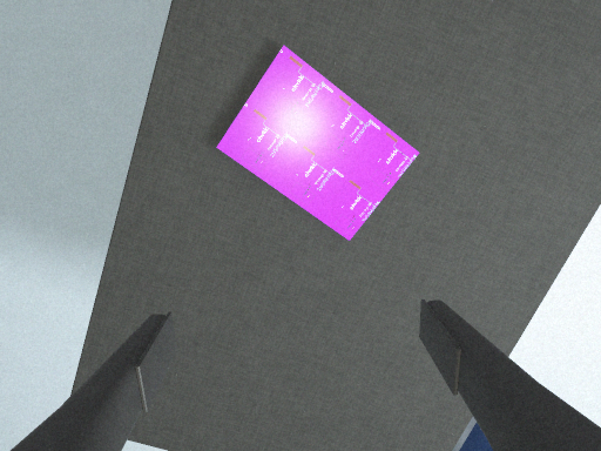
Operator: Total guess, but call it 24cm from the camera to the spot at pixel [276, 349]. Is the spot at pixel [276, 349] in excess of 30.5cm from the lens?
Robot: Yes
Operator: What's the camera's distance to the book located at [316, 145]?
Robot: The depth of the book located at [316, 145] is 39cm.
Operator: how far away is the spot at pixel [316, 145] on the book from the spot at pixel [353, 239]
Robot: The 3D distance between the spot at pixel [316, 145] on the book and the spot at pixel [353, 239] comes to 11.6cm.
